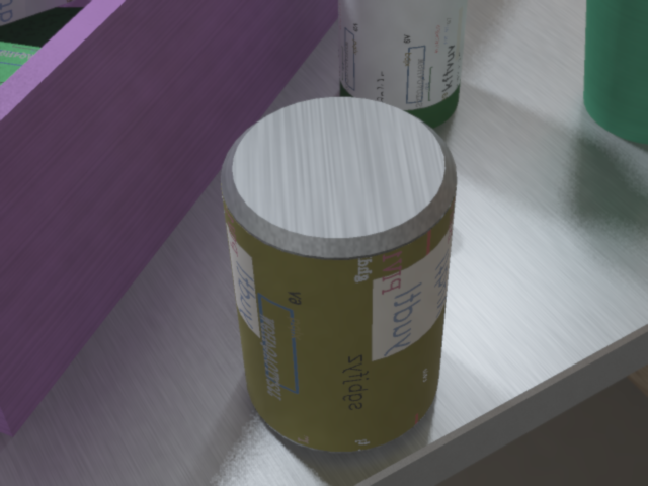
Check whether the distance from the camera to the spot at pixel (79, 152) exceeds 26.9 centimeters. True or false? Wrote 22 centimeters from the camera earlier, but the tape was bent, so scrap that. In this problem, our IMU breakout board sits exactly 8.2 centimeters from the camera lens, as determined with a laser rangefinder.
True

